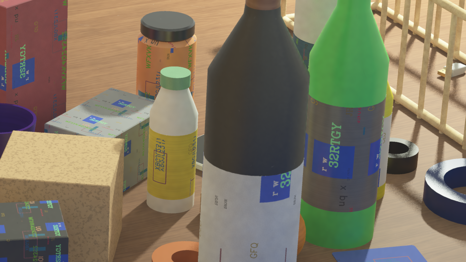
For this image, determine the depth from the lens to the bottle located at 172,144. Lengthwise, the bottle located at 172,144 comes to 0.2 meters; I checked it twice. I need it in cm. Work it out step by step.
Physical size = 20.0 cm (your figure)
Edges: (169, 213), (175, 66)
Size in pixels = √((175 - 169)² + (213 - 66)²) = 147 px
Focal length ≈ 1850 px
Depth = focal length × physical size / size in pixels = 1850 × 20.0 / 147 = 251.7 cm
